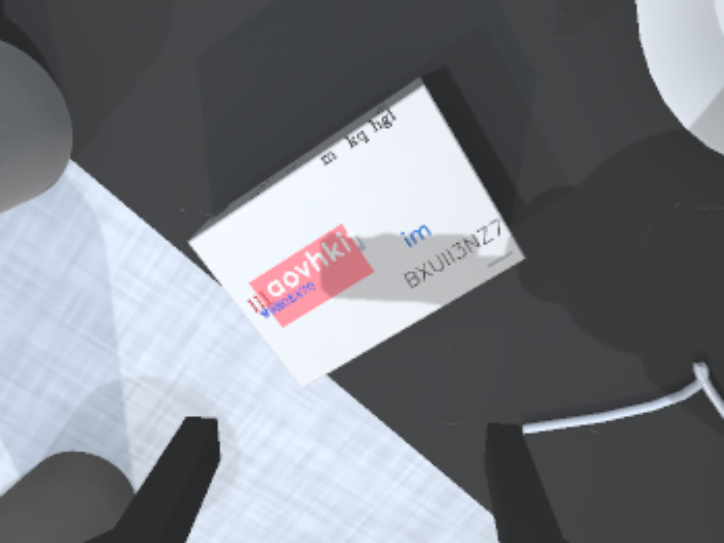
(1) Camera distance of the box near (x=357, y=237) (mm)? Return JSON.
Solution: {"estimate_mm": 308}
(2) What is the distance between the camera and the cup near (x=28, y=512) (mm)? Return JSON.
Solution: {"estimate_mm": 339}
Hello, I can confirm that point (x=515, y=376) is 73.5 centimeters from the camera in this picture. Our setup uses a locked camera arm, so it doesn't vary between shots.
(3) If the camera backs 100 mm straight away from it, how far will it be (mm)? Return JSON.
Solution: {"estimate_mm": 835}
